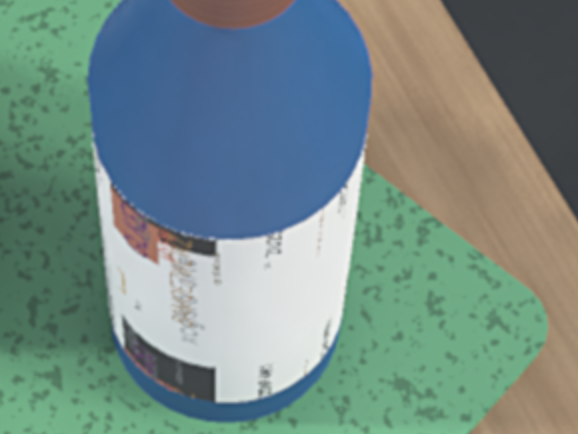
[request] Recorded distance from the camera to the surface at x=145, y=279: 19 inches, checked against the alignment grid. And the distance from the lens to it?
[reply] 19 inches
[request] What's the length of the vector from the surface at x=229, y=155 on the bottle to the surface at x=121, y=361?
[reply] Approximately 5.6 inches
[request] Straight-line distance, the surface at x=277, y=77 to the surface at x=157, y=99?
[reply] Approximately 1 inch
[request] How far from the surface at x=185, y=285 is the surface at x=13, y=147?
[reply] Approximately 5 inches
